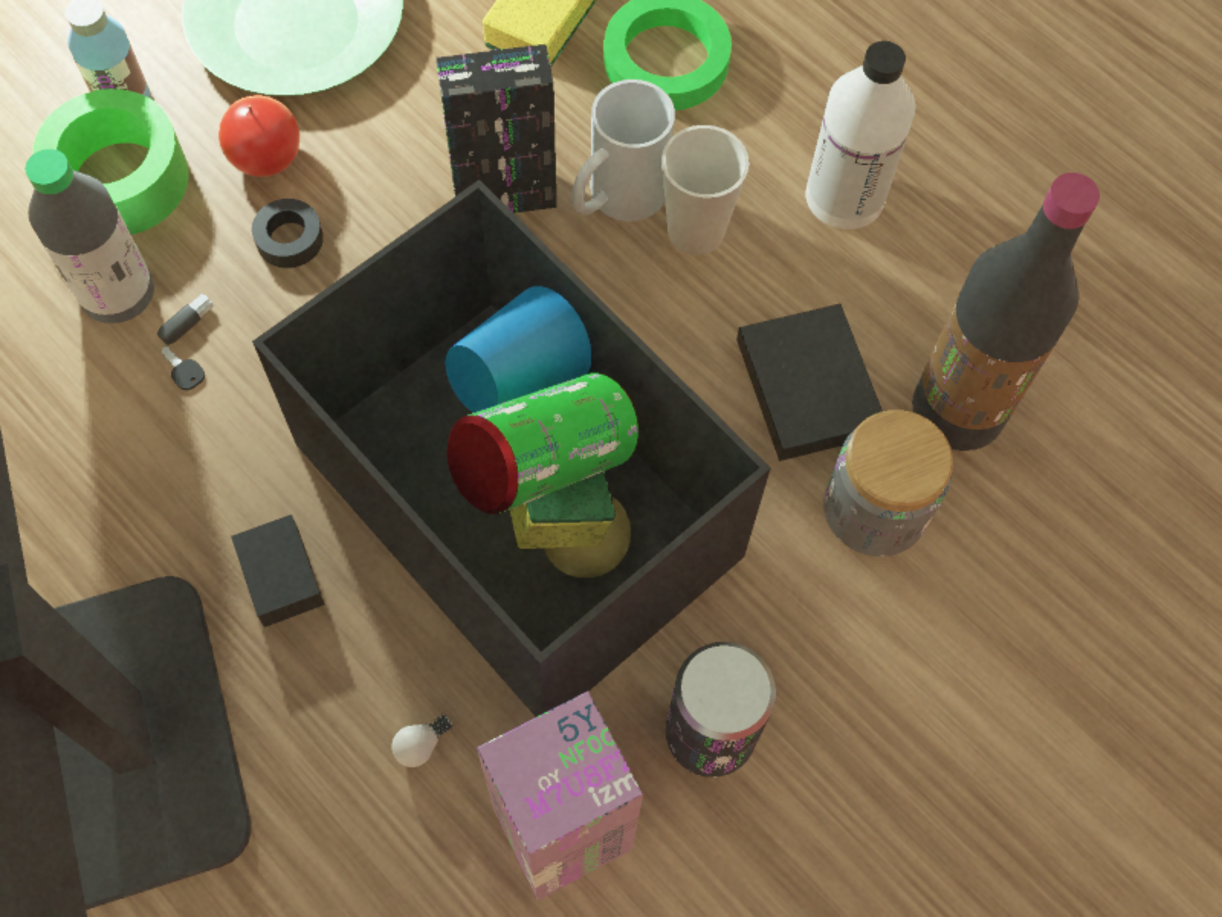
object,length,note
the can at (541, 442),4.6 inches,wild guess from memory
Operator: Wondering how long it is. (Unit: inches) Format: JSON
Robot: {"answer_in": 5.2}
